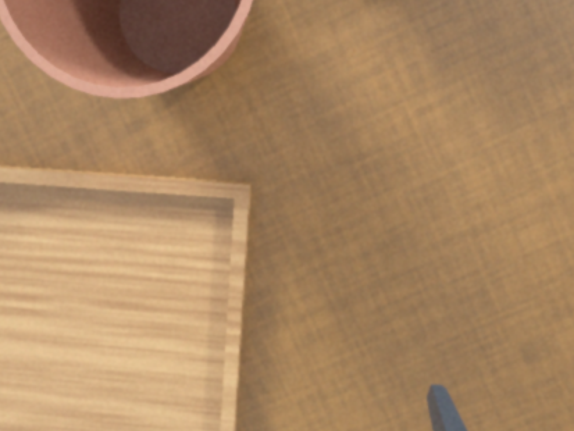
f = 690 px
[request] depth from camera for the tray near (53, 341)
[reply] 30.7 centimeters
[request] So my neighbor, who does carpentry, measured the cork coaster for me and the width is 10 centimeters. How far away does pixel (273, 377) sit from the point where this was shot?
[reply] 31.1 centimeters
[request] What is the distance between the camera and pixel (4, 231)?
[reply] 30.1 centimeters
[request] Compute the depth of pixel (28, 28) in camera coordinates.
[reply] 20.2 centimeters
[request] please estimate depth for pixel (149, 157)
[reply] 30 centimeters
